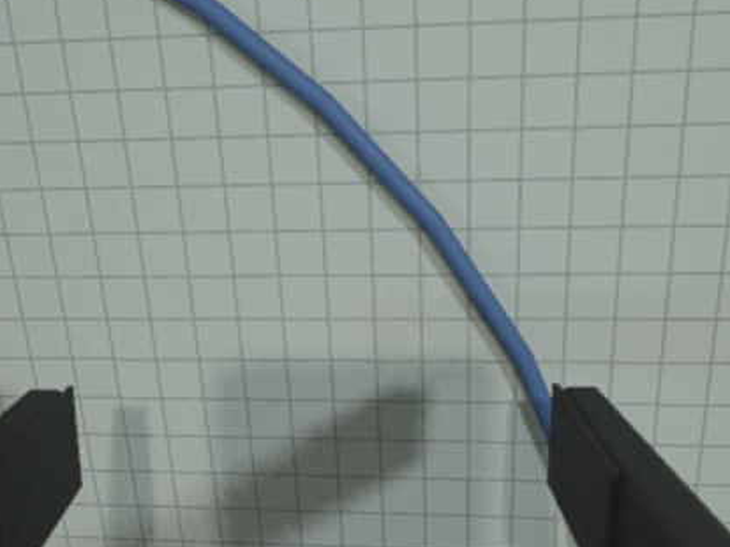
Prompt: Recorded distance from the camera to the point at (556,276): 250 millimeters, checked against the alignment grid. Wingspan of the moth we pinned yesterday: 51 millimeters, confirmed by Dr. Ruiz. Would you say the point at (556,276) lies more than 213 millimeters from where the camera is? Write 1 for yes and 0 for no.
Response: 1

